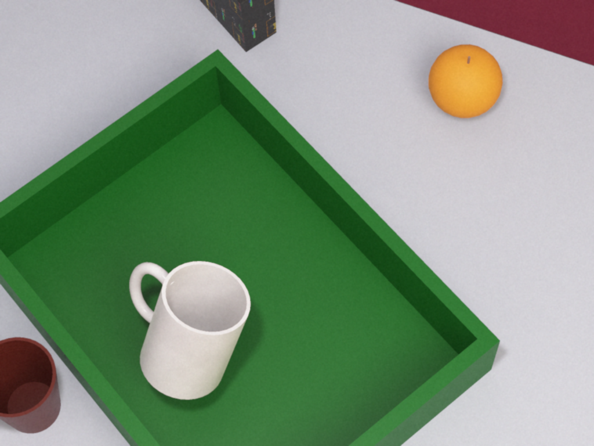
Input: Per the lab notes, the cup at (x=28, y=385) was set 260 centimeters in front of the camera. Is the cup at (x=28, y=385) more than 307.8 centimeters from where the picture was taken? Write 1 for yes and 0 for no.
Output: 0
